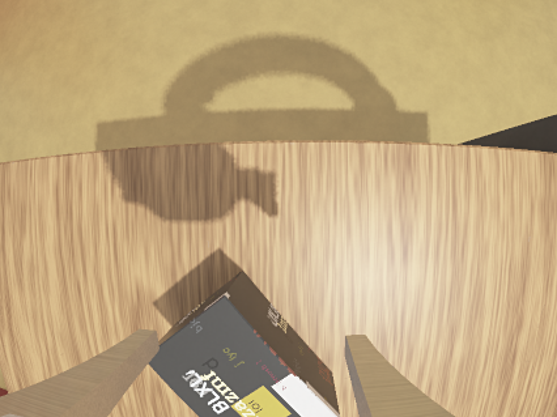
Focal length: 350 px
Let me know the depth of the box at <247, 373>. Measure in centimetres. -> 18.5cm
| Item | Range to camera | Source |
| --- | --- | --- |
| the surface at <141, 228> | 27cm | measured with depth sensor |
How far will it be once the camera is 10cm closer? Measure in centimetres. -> 17cm
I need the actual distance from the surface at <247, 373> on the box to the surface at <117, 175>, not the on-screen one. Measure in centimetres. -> 18.8cm
